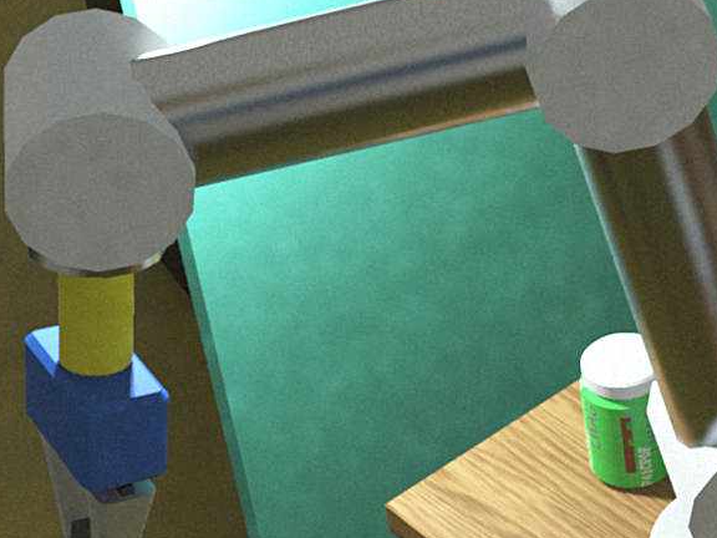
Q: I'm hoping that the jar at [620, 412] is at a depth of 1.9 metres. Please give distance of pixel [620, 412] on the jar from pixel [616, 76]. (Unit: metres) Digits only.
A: 0.42
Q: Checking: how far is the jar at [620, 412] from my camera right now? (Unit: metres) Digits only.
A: 1.65
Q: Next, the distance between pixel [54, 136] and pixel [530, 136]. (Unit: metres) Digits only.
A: 0.7
